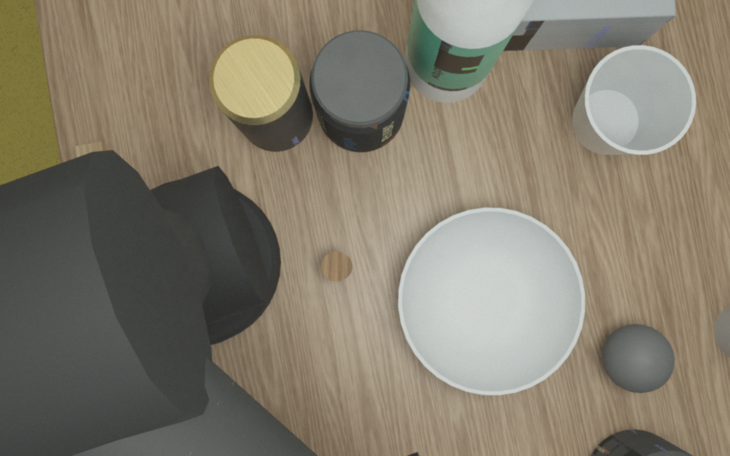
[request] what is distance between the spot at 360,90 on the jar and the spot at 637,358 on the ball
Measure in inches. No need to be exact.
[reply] Roughly 12 in
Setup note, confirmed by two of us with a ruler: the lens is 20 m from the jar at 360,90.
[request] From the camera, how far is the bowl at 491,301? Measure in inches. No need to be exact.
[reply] Roughly 23 in
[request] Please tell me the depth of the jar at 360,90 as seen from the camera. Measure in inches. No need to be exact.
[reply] I think there's been a mix-up: it looks like 20 in, not 20 m.
